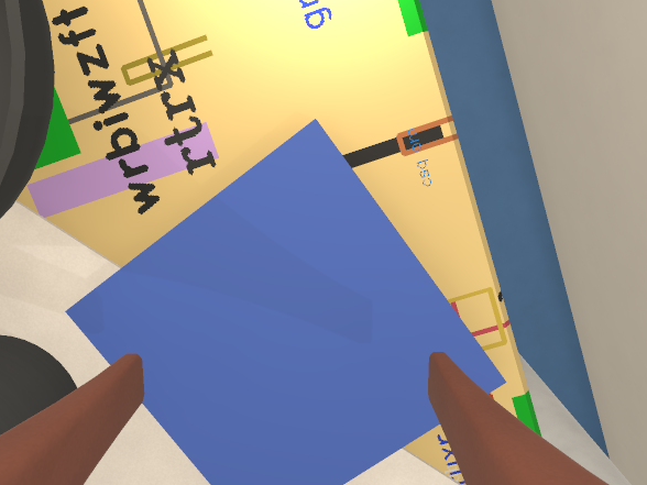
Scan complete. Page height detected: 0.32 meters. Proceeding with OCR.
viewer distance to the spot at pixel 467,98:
1.01 meters.
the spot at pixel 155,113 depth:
0.15 meters.
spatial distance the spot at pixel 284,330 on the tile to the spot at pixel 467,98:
0.97 meters.
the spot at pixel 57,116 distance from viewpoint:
0.15 meters.
